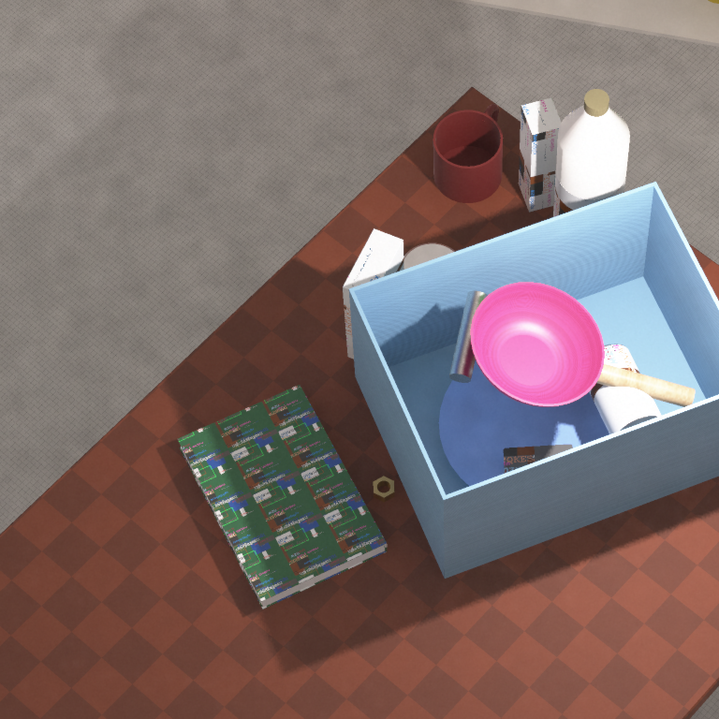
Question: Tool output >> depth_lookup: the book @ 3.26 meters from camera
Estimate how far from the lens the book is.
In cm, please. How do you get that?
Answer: Depth ≈ 326.0 cm, as given
No estimate is needed, so the answer is 326.0 cm.
